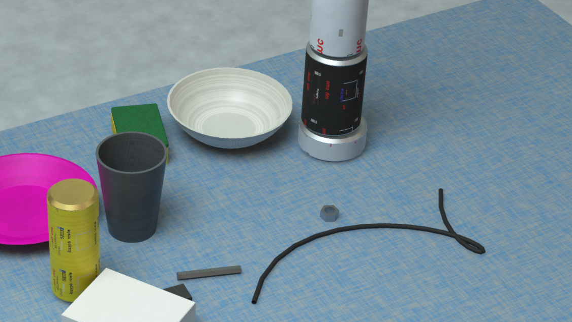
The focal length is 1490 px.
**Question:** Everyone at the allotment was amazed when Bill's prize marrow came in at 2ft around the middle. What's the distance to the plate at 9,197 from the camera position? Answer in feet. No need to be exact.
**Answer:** 6ft

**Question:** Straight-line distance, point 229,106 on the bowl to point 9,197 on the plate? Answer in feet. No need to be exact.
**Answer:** 1ft

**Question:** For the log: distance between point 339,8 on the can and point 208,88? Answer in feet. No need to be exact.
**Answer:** 1ft

